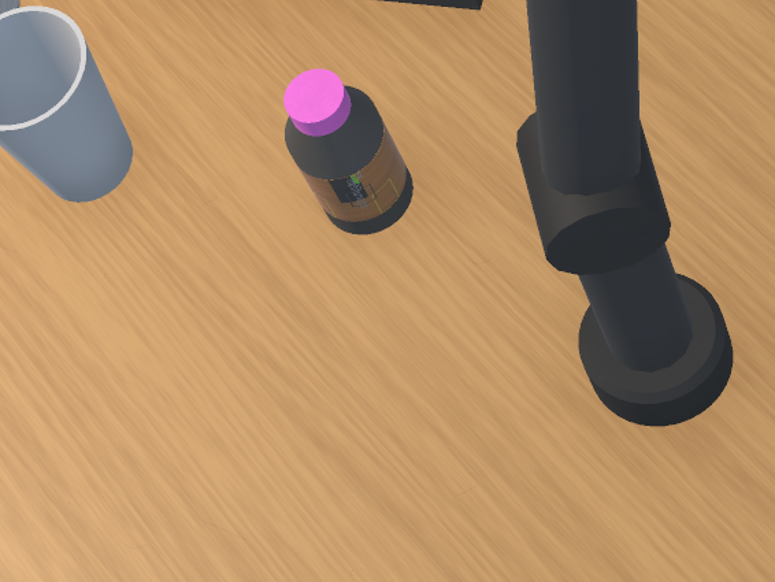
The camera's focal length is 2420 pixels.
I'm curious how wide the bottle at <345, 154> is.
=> 46mm
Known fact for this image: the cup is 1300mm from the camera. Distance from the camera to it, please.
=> 1300mm
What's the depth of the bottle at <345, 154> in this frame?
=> 1184mm
